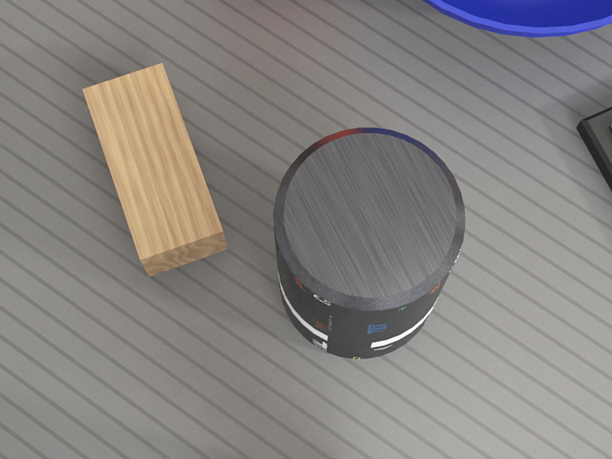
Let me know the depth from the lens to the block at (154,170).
about 0.513 meters
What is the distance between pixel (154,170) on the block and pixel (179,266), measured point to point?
about 0.049 meters
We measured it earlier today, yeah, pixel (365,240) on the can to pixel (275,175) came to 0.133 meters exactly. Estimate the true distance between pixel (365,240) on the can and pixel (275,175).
0.133 meters
